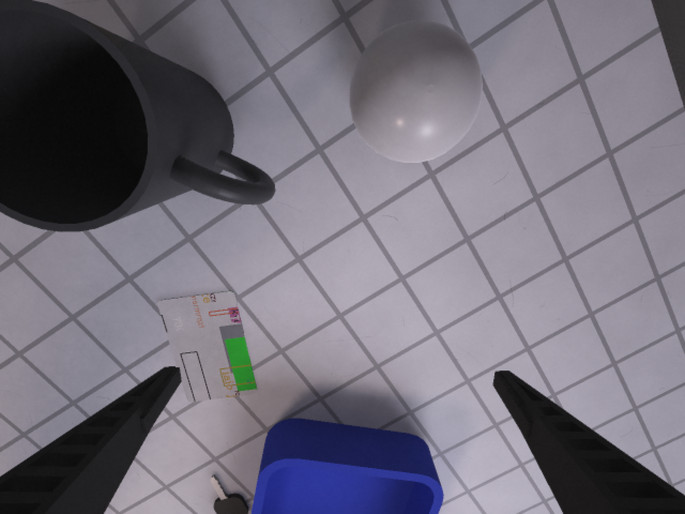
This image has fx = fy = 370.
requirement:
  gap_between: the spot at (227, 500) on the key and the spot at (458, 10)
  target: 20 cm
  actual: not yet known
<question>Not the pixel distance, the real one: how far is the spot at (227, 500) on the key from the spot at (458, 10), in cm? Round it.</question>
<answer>about 39 cm</answer>
